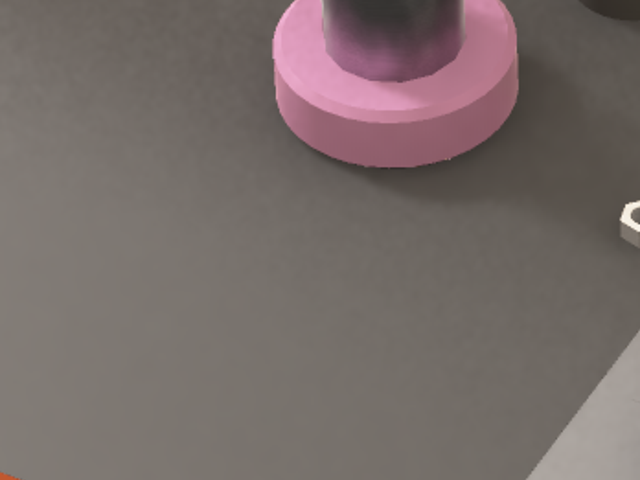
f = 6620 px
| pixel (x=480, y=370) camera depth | 291 centimetres |
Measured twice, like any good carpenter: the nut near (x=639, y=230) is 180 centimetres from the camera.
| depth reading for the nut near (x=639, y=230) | 180 centimetres |
